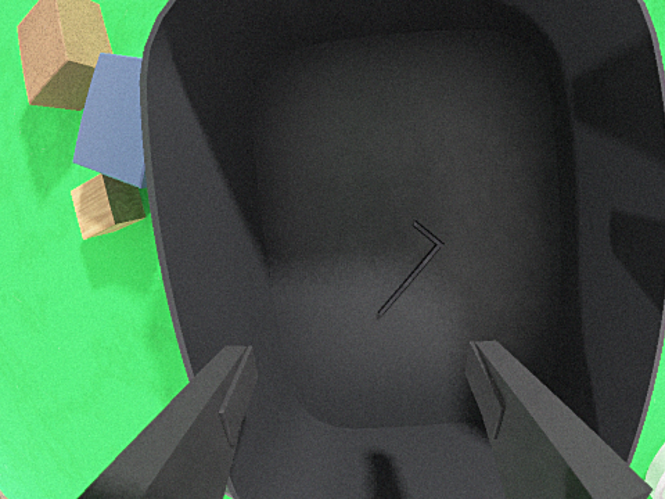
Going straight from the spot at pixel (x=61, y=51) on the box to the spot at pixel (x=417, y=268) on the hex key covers 209 millimeters.
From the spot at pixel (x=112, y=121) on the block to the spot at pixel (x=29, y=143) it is 141 millimeters.
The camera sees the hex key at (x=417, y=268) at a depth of 166 millimeters.
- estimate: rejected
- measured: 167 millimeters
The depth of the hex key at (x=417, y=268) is 167 millimeters.
